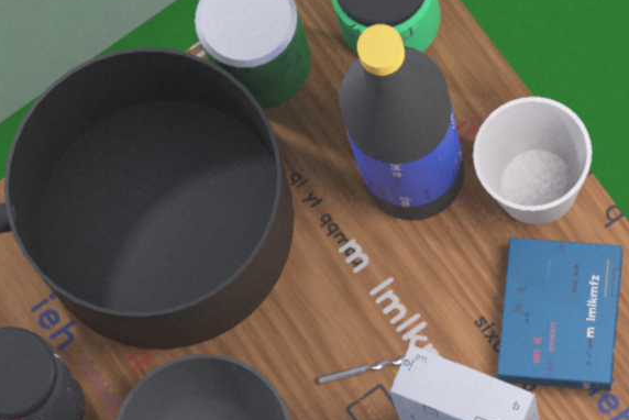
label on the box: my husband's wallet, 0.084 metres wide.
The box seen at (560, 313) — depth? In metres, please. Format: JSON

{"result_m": 2.69}

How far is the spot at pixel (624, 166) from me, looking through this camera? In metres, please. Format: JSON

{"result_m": 3.63}

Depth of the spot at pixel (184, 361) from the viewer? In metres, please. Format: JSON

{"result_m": 2.69}

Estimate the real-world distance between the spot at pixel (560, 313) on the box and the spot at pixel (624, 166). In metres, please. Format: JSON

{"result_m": 0.96}

